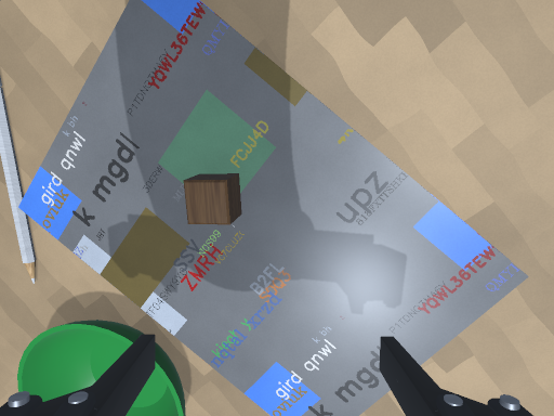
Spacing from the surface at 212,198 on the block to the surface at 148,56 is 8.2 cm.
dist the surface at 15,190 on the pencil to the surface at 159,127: 12.3 cm.
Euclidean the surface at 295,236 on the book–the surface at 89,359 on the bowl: 18.9 cm.
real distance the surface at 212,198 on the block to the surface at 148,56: 8.2 cm.
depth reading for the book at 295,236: 19.4 cm.
